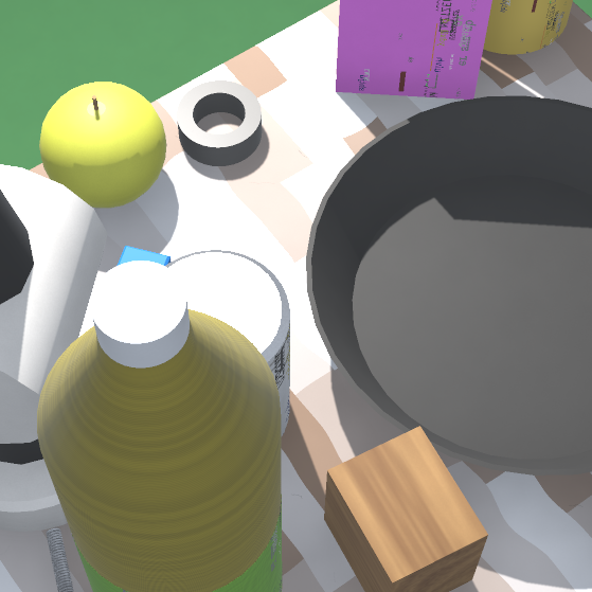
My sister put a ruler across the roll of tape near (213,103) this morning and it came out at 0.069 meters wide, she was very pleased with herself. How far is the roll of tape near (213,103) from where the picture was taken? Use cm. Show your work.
Physical size = 6.9 cm (as stated)
Opposite edges: (178, 123), (261, 123)
Apparent size = 261 - 178 = 83 px
Focal length ~ 1370 px
Depth = focal length * physical size / apparent size = 1370 * 6.9 / 83 = 113.9 cm
